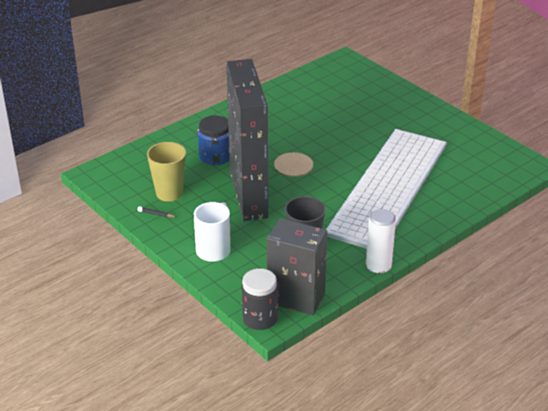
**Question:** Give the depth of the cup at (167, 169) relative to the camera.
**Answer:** 2.31 metres

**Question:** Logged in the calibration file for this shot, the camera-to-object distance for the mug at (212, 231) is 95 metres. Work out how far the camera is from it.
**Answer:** Roughly 2.17 metres. The 95 metres figure must have the wrong number or unit.

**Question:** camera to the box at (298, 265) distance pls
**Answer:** 2.02 metres

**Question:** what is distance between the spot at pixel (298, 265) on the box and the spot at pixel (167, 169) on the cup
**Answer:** 0.44 metres

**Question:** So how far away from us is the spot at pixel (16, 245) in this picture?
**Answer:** 3.53 metres

